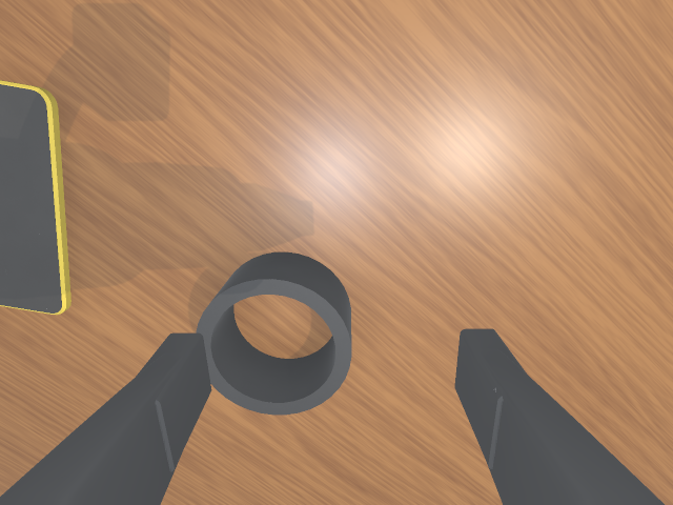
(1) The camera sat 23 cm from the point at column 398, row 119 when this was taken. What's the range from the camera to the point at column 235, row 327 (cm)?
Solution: 27.5 cm
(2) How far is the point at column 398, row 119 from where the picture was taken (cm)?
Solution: 23 cm
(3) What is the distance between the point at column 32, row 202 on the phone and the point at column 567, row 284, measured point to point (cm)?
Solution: 36.3 cm
